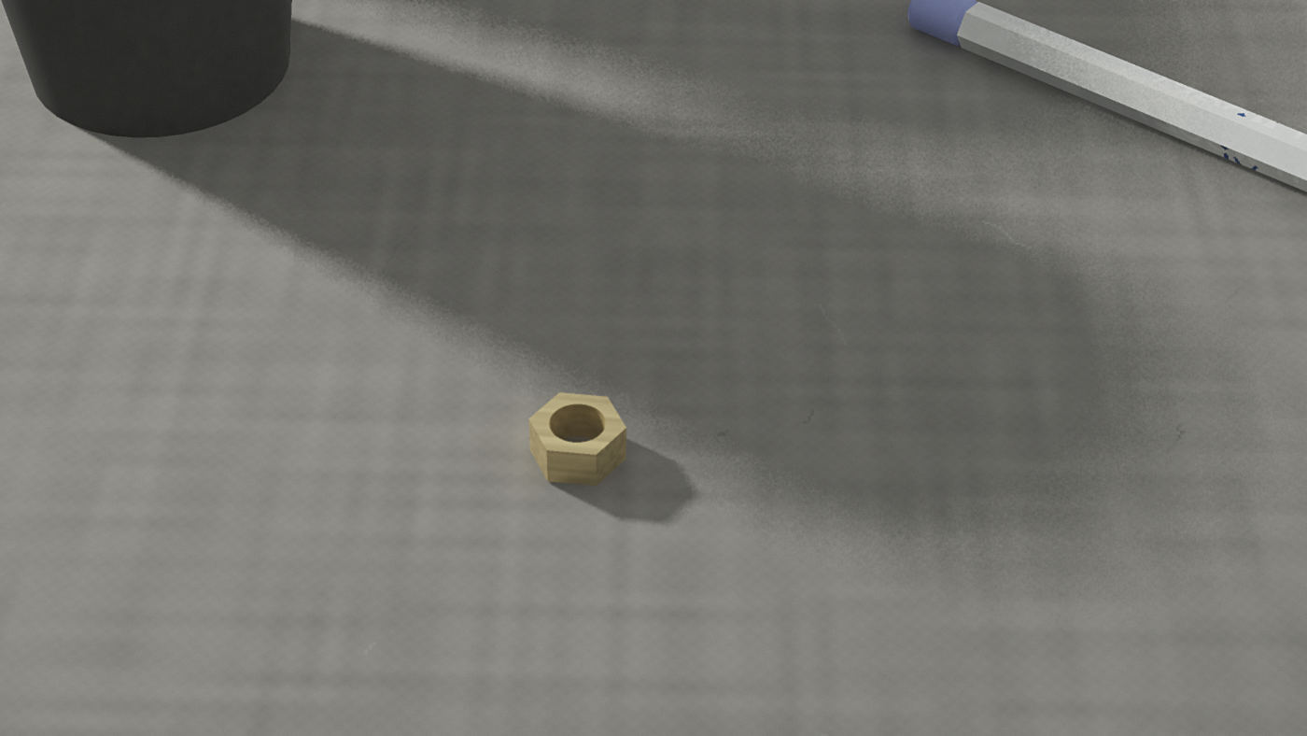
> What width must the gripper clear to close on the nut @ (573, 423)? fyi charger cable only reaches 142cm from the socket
1.4cm.
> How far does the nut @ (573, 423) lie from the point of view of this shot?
34.3cm.
